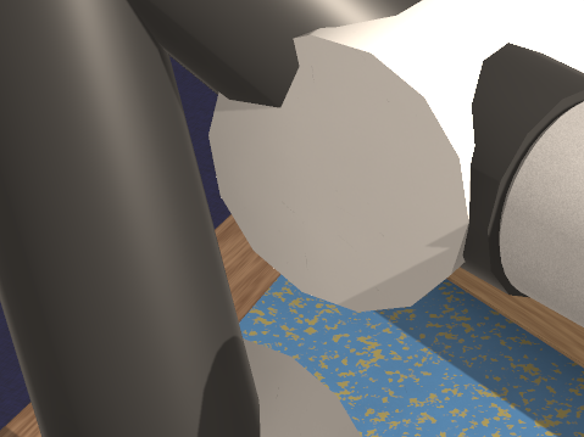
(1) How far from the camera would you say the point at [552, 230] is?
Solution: 66.4 centimetres
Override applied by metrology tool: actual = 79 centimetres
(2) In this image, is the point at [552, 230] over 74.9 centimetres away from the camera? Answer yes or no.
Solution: yes
